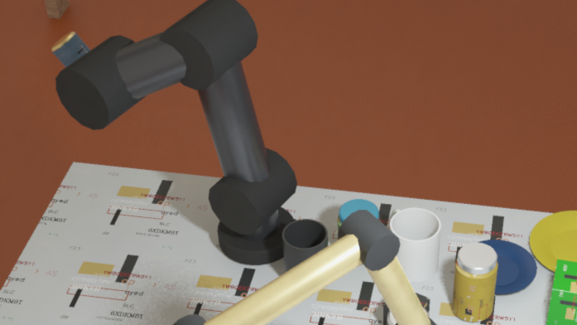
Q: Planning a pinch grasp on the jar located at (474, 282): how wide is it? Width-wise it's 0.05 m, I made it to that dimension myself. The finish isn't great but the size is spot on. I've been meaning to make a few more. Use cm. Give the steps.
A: Real span = 5.0 cm (given)
So the width is 5.0 cm.
